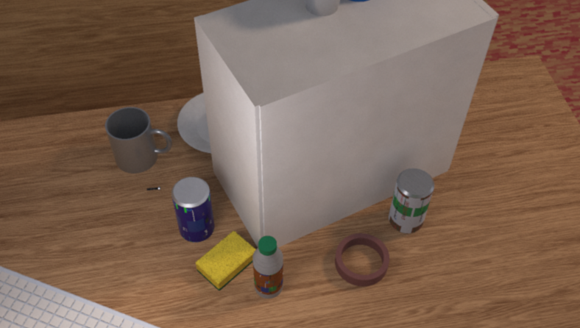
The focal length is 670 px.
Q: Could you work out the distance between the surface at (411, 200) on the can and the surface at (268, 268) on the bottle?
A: 28 cm
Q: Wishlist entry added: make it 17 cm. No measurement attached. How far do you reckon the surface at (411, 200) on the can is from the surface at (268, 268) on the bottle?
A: 28 cm
